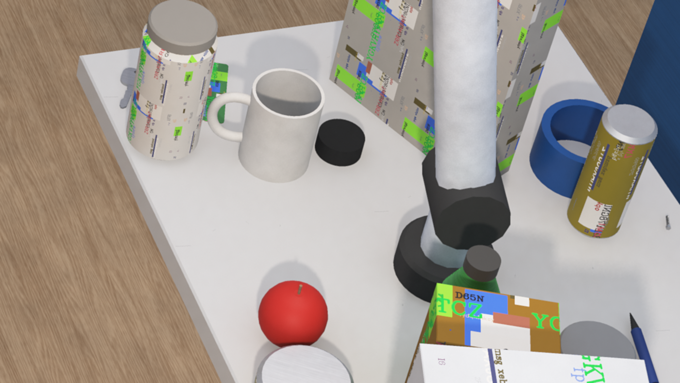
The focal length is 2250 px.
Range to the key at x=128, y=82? 2.17 m.
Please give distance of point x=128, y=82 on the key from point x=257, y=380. 0.4 m.
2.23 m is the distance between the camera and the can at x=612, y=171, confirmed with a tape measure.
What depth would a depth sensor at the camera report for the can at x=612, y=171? 2.23 m.
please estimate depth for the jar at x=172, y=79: 2.18 m.
